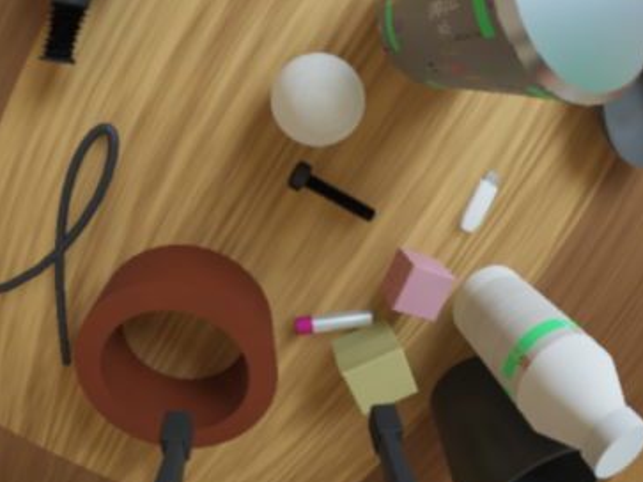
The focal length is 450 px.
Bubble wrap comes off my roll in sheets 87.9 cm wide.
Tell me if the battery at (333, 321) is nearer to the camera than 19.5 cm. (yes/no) No.
